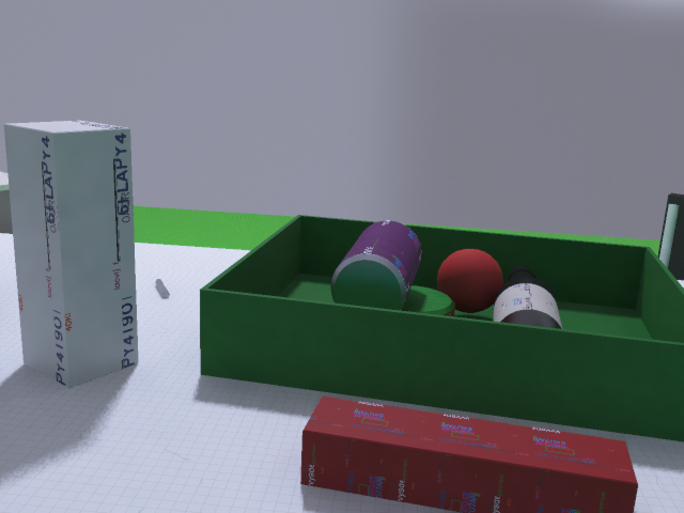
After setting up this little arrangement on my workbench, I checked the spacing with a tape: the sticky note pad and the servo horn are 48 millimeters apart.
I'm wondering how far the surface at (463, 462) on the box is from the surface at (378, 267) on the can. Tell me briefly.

Approximately 216 millimeters.

